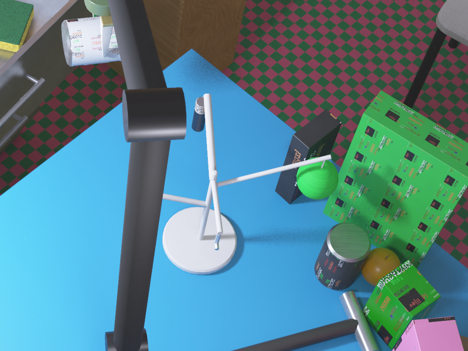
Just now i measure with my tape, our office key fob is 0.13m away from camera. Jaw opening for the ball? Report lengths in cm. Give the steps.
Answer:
Distance from the camera: about 162.9 cm
Opposite edges: (298, 186), (338, 176)
Span in pixels = sqrt((338 - 298)^2 + (186 - 176)^2) = 41 px
Focal length: about 1040 px
Actual span = distance from the camera * span in pixels / focal length = 162.9 * 41 / 1040 = 6.4 cm
